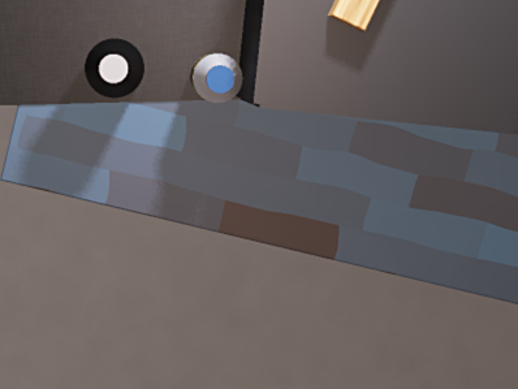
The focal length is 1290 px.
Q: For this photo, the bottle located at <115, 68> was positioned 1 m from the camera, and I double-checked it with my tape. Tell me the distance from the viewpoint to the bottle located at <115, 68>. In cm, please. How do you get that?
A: Depth = 100.0 cm (given)
Answer: 100.0 cm
